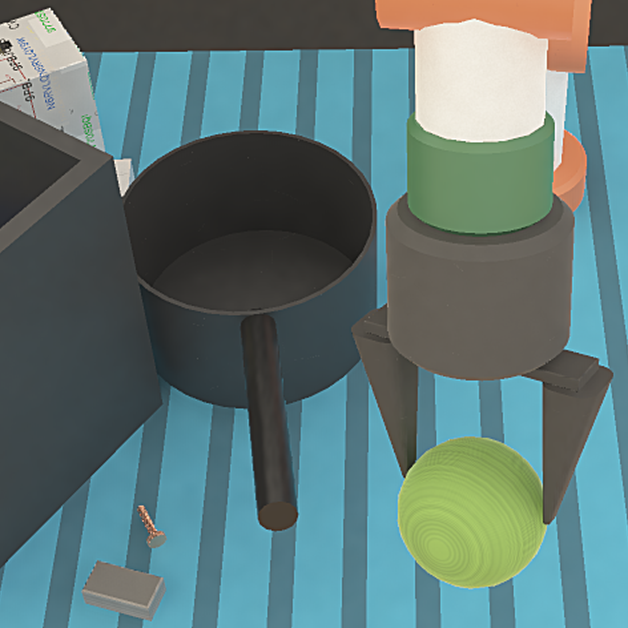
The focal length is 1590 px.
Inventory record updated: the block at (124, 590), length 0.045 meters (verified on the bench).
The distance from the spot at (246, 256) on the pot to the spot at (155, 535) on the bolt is 0.244 meters.
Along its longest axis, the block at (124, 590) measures 0.045 meters.
